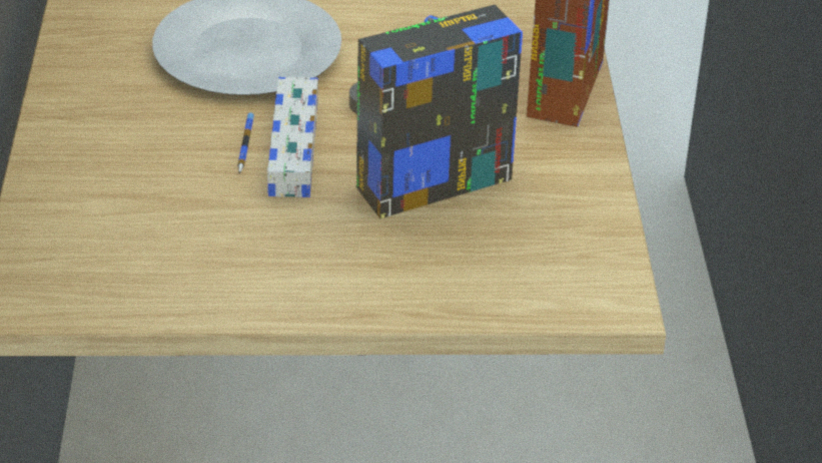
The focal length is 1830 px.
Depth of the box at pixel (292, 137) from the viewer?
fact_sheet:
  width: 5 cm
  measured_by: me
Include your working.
True size = 5.0 cm (from the question)
Opposite edges: (271, 135), (314, 138)
Apparent size = sqrt((314 - 271)**2 + (138 - 135)**2) = 43 px
Distance from the camera = focal length * true size / apparent size = 1830 * 5.0 / 43 = 212.8 cm
